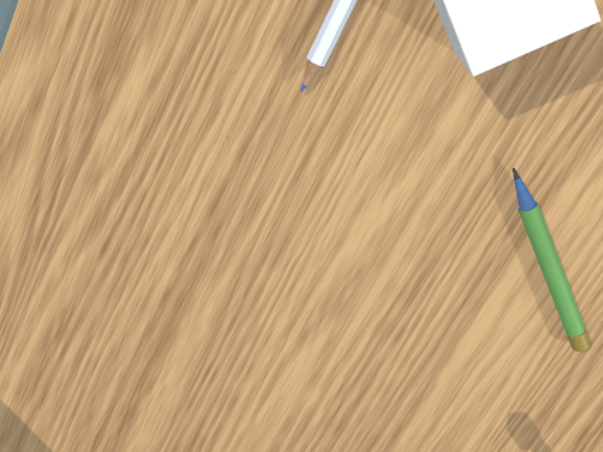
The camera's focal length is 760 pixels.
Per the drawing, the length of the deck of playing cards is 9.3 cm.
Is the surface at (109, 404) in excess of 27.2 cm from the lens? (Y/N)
Y
